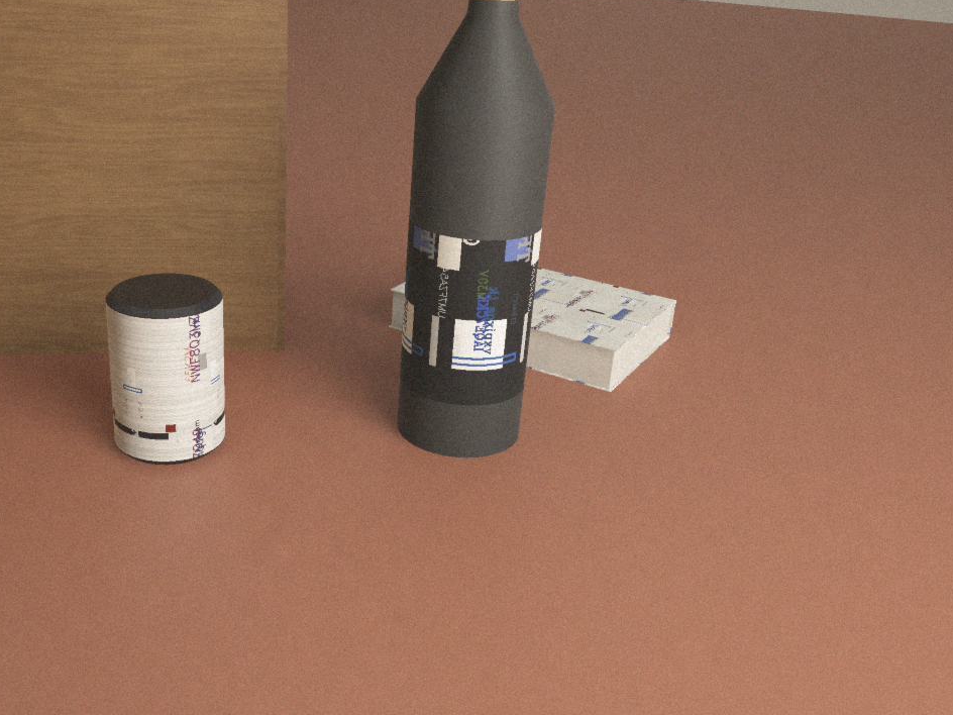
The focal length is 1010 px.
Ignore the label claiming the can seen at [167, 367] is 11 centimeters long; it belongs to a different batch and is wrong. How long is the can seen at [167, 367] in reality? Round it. about 12 centimeters
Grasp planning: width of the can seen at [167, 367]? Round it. about 7 centimeters
